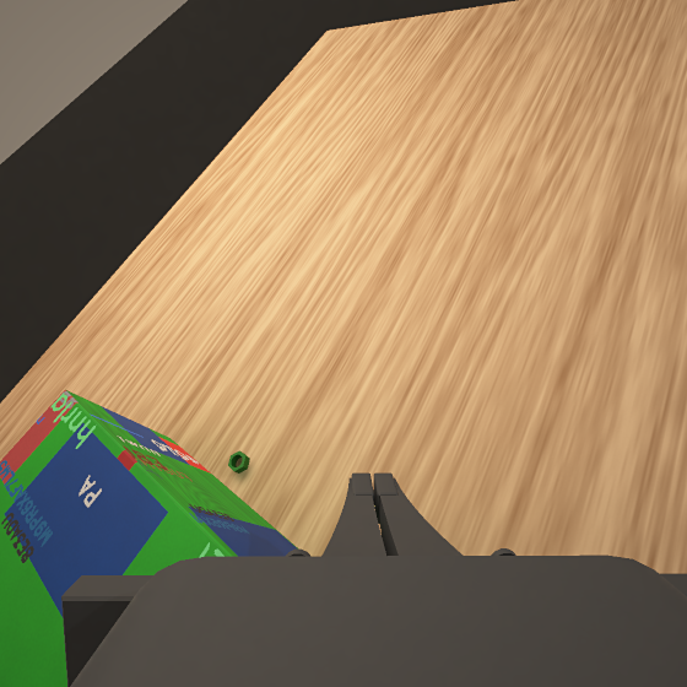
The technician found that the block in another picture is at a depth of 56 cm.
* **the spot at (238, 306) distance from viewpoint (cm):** 27.9
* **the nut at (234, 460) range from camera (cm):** 21.3
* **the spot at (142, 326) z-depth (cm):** 30.2
